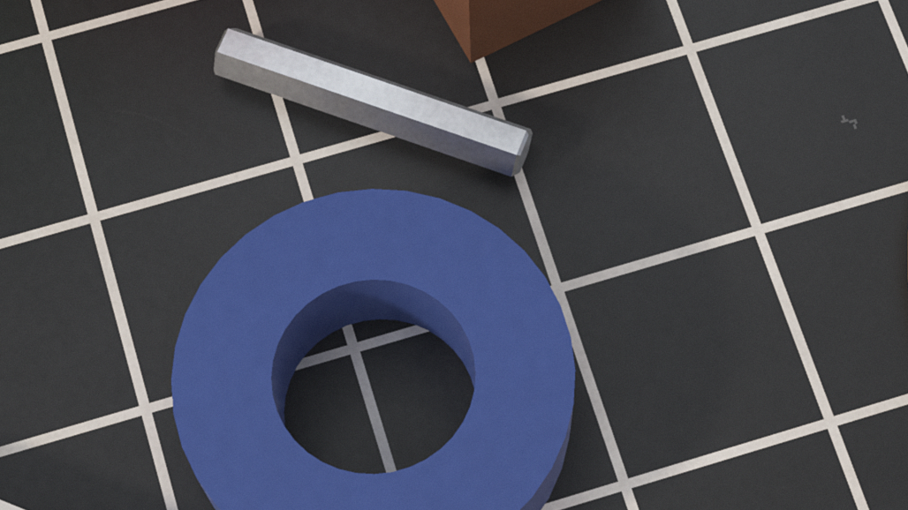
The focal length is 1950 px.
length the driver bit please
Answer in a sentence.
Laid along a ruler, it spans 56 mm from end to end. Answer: Along its longest axis, the driver bit measures 56 mm.
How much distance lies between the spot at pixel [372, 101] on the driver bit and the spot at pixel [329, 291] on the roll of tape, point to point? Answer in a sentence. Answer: The 3D distance between the spot at pixel [372, 101] on the driver bit and the spot at pixel [329, 291] on the roll of tape comes to 39 mm.
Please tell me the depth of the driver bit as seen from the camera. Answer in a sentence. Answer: The z-distance from the camera to the driver bit is 327 mm.
